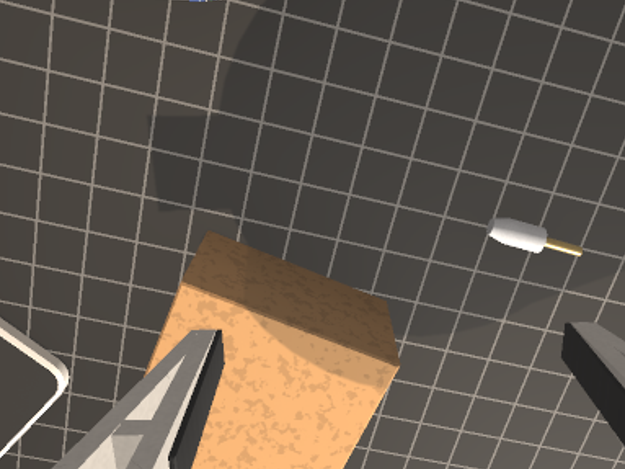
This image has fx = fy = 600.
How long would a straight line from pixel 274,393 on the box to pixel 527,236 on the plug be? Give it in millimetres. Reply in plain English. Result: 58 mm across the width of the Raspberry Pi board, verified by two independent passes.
They're about 114 mm apart.

